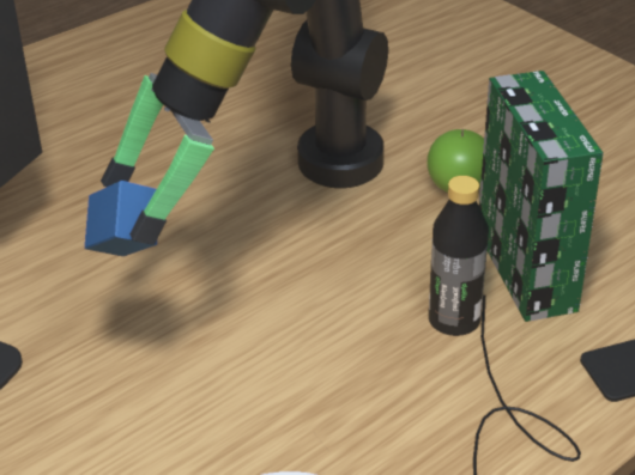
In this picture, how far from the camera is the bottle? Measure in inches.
48
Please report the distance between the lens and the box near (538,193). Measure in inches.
47.2
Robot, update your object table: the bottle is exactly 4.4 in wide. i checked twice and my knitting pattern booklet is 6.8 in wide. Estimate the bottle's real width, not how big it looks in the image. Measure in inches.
4.4
